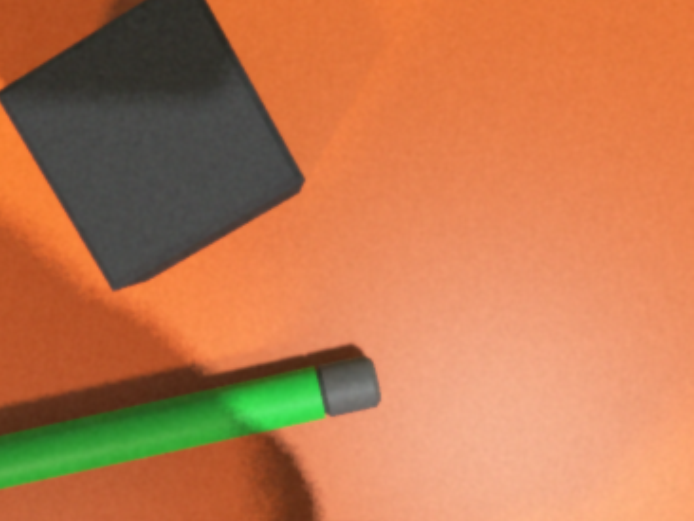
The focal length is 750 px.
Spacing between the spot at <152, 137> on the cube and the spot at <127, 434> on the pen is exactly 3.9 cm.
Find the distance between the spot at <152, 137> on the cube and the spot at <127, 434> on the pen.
3.9 cm
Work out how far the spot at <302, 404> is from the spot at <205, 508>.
approximately 2.2 cm
